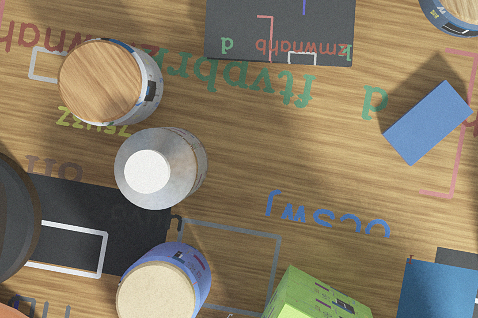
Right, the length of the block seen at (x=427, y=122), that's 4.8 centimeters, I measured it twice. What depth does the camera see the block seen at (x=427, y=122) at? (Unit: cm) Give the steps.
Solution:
Actual span = 4.8 cm (your figure)
Edge pixels: (395, 150), (459, 95)
Span in pixels = √((459 − 395)² + (150 − 95)²) = 84 px
Focal length ≈ 1170 px
Depth = focal length × actual span / span in pixels = 1170 × 4.8 / 84 = 66.9 cm
